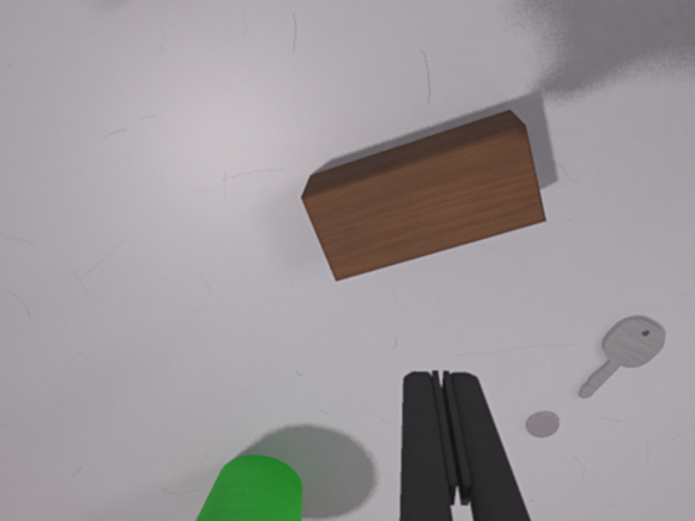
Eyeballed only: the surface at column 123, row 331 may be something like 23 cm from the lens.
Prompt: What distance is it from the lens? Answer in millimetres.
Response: About 297 millimeters.

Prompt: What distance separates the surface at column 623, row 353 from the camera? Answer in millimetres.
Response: I'd estimate 278 millimeters.

